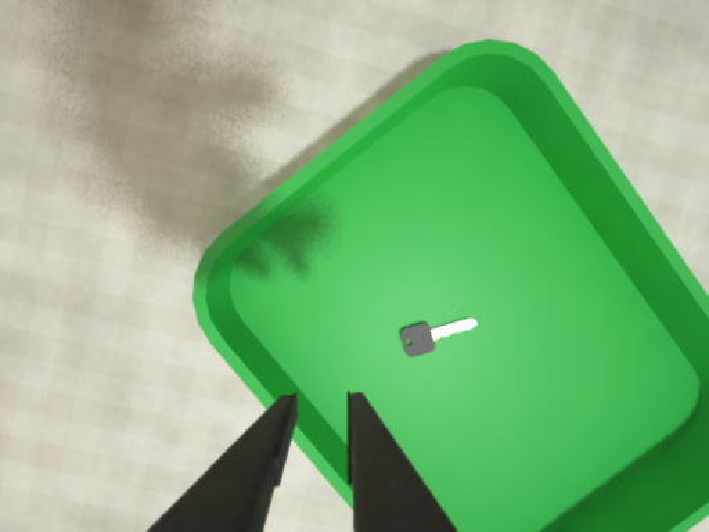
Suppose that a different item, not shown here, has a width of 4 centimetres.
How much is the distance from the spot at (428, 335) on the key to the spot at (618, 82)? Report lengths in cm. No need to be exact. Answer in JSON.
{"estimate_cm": 21}
